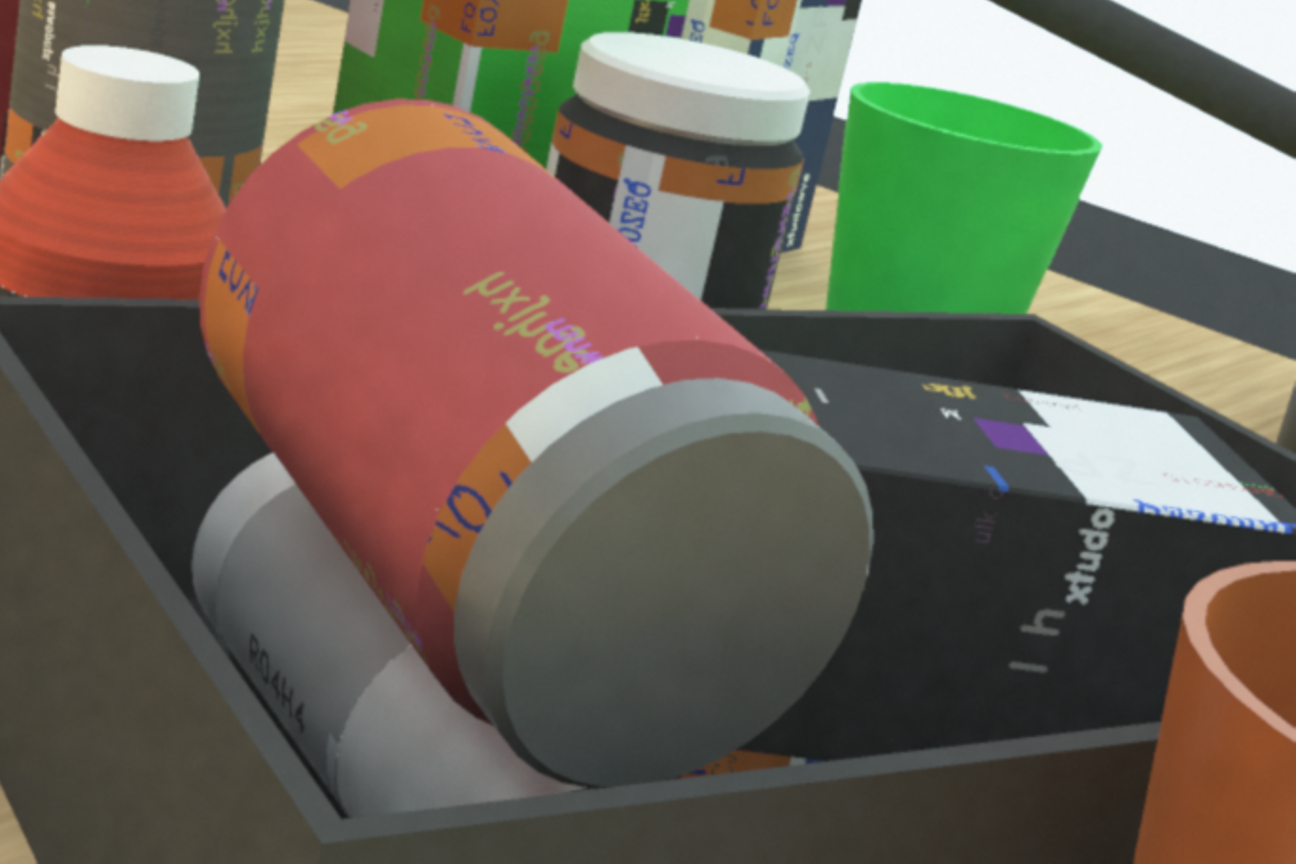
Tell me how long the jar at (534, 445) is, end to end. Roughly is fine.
My estimate is 14 centimeters.
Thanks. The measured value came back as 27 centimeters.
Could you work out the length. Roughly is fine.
That's given as 27 centimeters.
